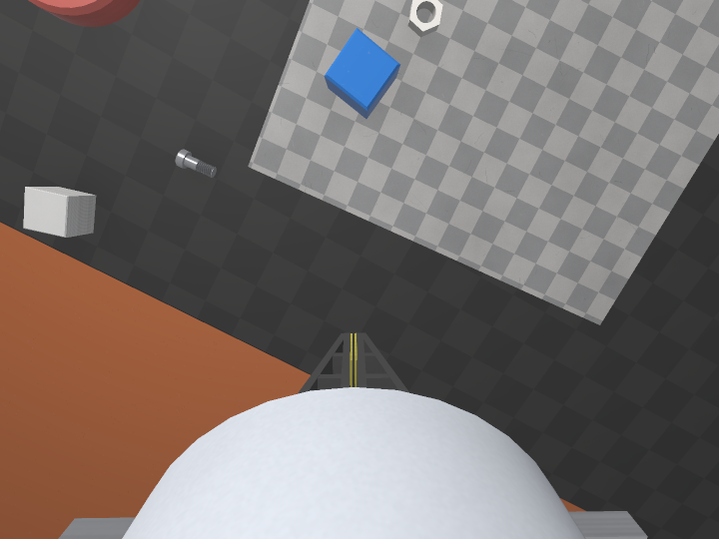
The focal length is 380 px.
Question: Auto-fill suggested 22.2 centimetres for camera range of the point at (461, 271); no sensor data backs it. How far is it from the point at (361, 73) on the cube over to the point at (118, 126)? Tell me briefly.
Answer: About 17.5 centimetres.

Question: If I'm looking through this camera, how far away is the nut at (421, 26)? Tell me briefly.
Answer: Somewhere near 24.2 centimetres.

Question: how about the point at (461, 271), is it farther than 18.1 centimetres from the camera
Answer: Yes

